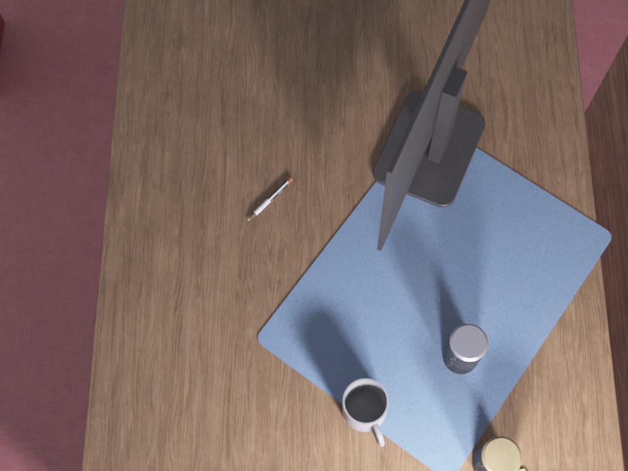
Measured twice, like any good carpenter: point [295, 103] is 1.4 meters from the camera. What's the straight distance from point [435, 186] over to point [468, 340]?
about 0.27 meters
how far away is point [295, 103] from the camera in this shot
1.4 meters
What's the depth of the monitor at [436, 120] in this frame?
about 1.23 meters
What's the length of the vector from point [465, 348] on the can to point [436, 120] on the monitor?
about 0.32 meters
